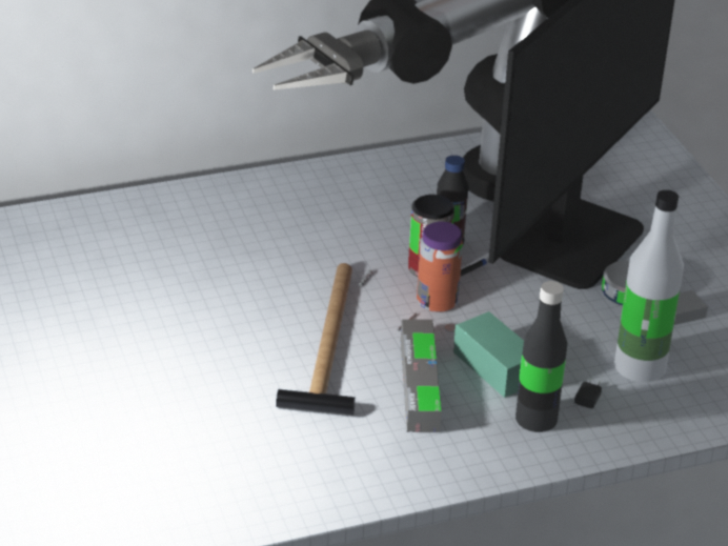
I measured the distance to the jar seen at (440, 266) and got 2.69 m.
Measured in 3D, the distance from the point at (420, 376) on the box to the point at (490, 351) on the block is 0.11 m.
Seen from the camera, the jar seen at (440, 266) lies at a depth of 2.69 m.
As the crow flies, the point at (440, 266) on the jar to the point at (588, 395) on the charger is 0.3 m.
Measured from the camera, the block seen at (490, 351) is 2.59 m away.
